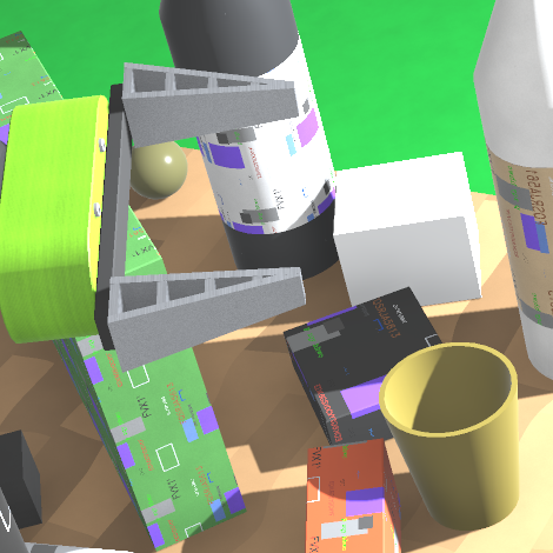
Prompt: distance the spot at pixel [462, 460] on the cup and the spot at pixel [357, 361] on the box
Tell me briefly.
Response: About 13.8 cm.

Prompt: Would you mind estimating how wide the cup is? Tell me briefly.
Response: Roughly 6.2 cm.

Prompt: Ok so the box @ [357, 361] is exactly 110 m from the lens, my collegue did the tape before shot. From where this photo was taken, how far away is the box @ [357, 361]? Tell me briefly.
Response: It looks closer to 108.2 cm, so I'd double-check that 110 m.

